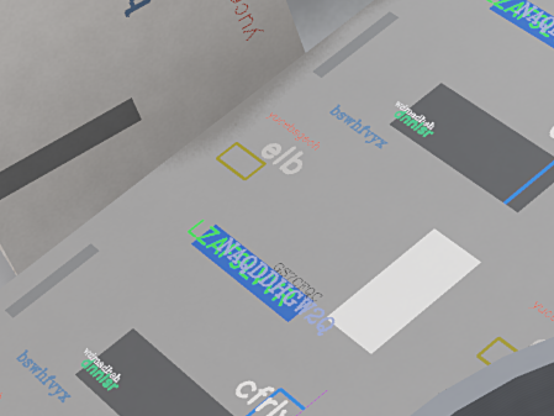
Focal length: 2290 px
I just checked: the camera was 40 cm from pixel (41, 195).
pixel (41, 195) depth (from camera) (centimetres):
40
